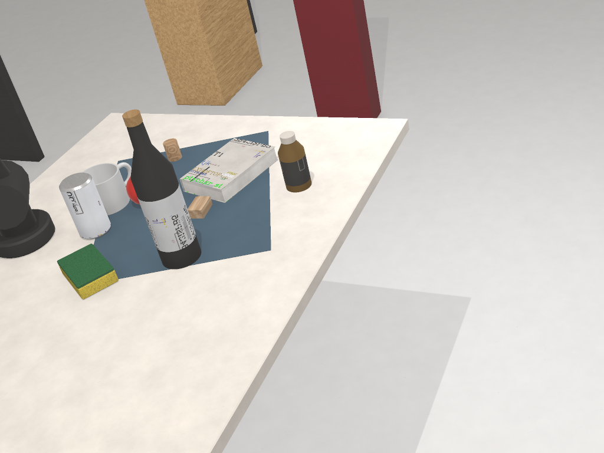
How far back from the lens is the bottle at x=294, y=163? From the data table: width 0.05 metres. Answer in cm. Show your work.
True span ≈ 5.0 cm (from the question)
Edges: (280, 164), (306, 158)
Apparent span = √((306 - 280)² + (164 - 158)²) = 27 px
Focal length ≈ 800 px
Distance = focal length × true span / apparent span = 800 × 5.0 / 27 = 148.1 cm
